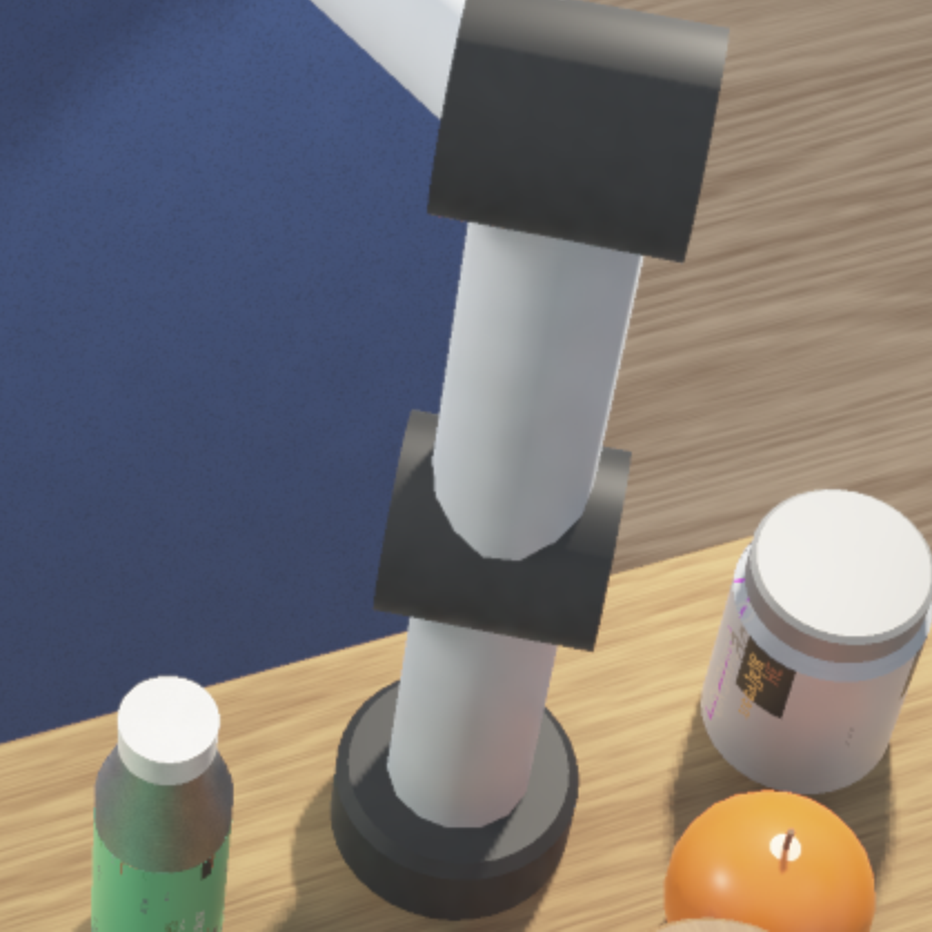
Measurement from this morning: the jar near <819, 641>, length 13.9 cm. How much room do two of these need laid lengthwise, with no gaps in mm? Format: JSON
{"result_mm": 278}

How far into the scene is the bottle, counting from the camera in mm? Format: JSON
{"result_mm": 1362}

